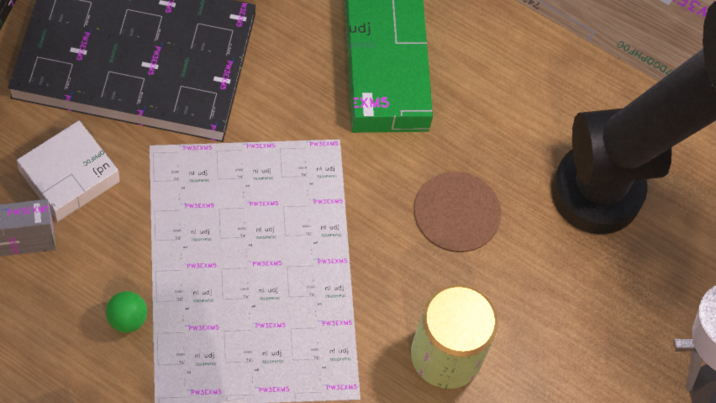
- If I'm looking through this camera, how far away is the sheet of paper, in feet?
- Seen from the camera, the sheet of paper lies at a depth of 5.6 ft.
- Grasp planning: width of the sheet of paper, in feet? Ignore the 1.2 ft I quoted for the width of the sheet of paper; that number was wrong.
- The width of the sheet of paper is 0.7 ft.
